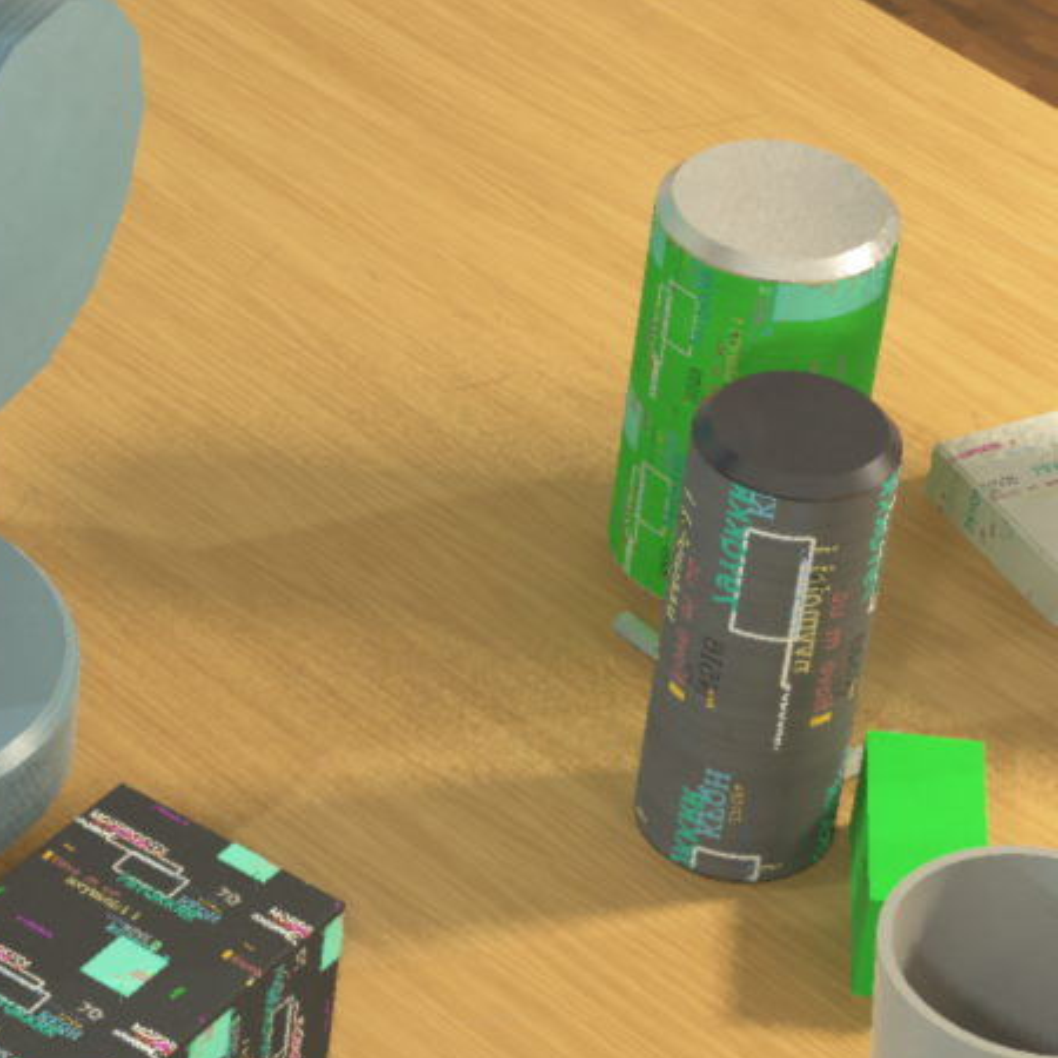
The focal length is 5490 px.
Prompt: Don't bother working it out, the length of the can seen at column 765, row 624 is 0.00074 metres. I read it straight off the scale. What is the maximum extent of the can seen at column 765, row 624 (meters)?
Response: It looks closer to 0.14 metres, so I'd double-check that 0.00074 metres.

